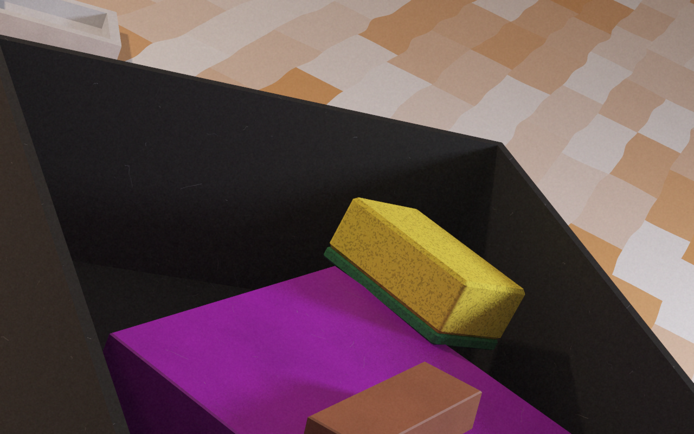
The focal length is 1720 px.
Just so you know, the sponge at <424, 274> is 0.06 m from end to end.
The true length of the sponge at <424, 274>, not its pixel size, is 0.06 m.
